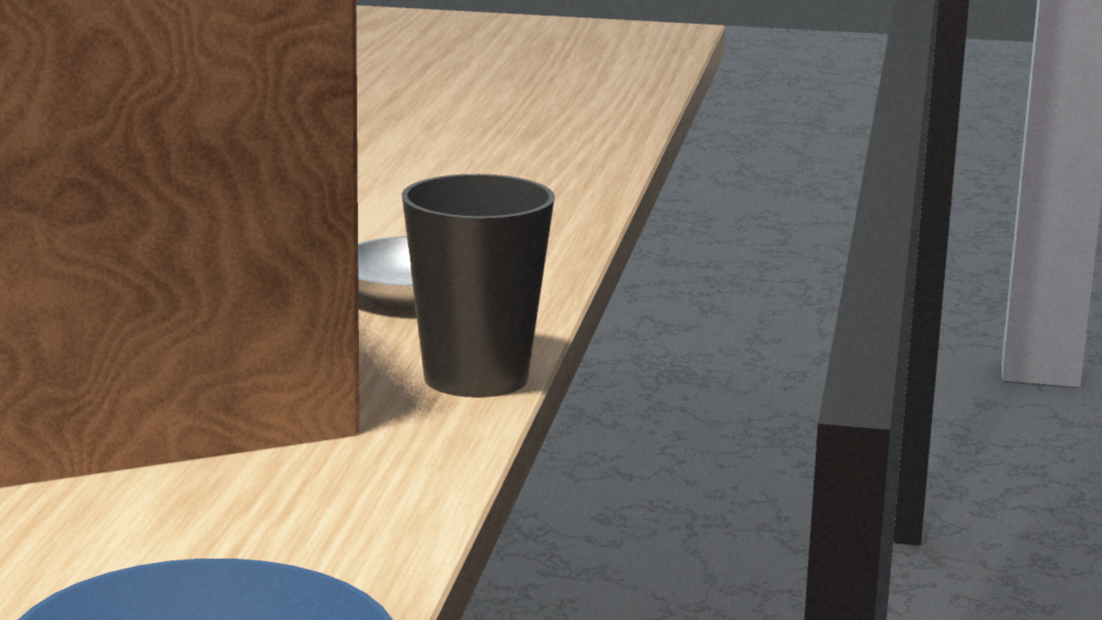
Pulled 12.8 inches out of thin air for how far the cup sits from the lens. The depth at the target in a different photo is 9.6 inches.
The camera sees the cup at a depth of 46.8 inches.
